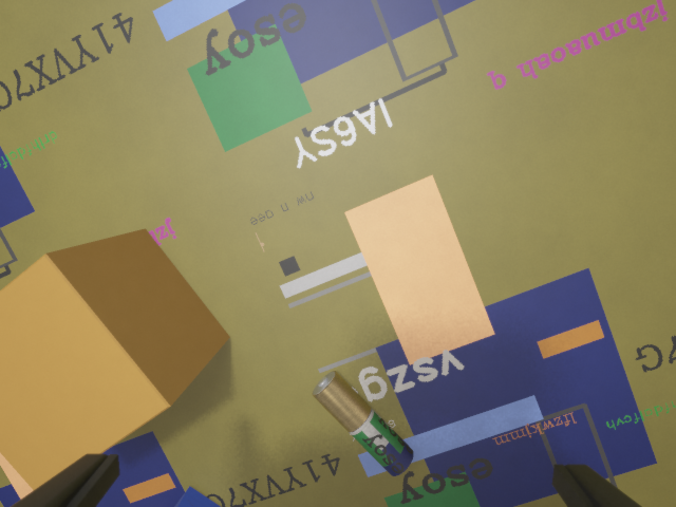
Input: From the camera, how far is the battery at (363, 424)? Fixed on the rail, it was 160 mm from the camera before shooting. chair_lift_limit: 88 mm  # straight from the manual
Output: 160 mm.
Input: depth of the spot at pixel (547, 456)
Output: Approx. 170 mm.
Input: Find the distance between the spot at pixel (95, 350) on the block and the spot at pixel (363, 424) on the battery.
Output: Approx. 93 mm.
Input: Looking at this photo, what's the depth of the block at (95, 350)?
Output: Approx. 118 mm.
